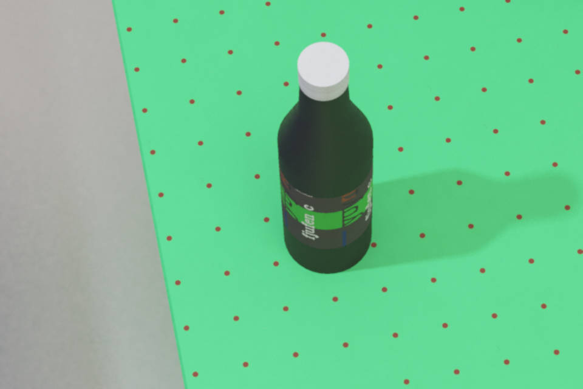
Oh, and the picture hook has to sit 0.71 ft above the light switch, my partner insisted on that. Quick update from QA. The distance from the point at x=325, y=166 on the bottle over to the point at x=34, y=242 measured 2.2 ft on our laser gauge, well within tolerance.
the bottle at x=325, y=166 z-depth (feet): 3.2
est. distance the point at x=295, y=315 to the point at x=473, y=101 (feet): 0.5
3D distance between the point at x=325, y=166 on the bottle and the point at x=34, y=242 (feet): 2.2
